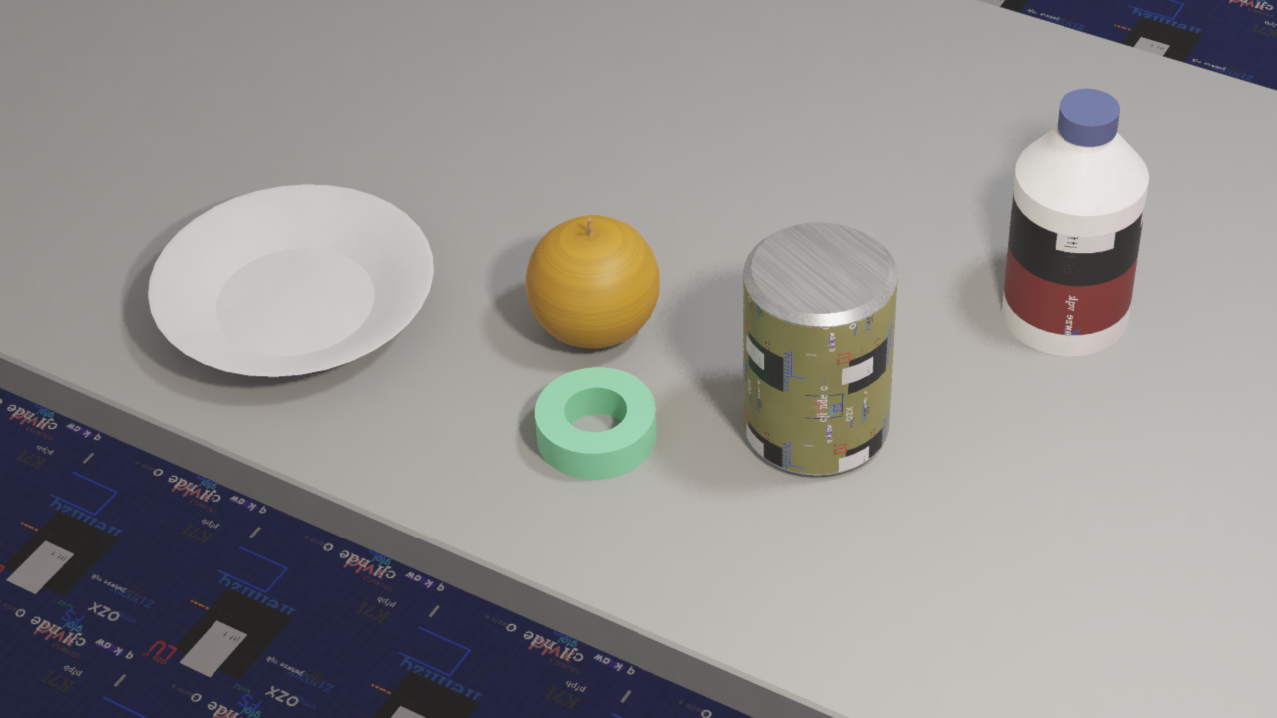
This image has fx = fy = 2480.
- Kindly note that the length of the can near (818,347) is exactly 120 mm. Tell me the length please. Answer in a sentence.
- It's 120 mm long.
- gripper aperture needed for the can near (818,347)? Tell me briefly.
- 69 mm
